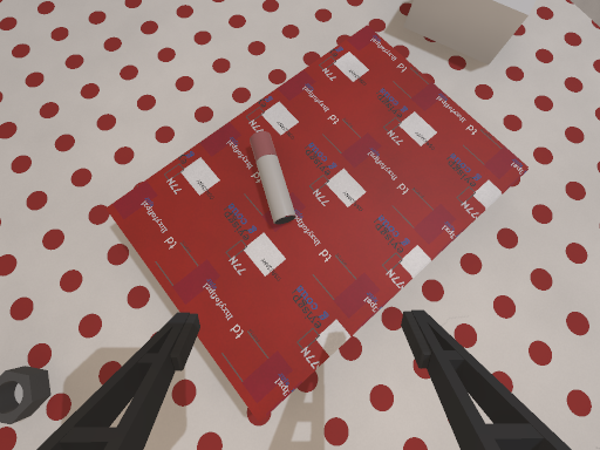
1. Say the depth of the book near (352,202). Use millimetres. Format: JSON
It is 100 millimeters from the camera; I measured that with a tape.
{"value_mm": 100}
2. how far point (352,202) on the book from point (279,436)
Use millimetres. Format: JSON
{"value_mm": 80}
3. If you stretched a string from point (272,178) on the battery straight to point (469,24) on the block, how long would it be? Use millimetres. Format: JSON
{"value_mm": 109}
